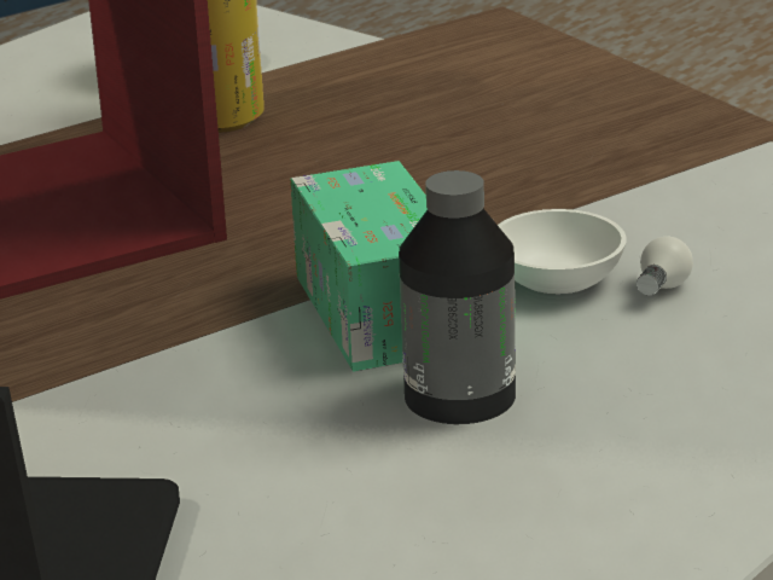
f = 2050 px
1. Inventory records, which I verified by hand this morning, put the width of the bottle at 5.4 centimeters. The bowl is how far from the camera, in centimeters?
113.5
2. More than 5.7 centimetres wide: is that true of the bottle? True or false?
false
